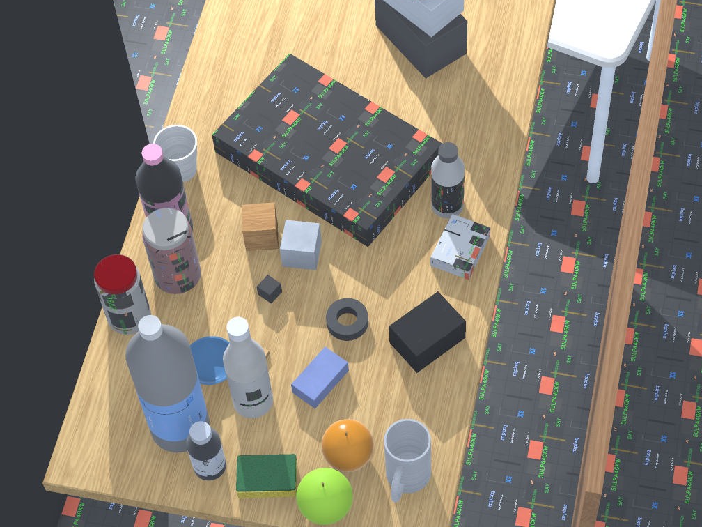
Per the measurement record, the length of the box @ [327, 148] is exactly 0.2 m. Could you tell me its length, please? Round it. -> 0.2 m
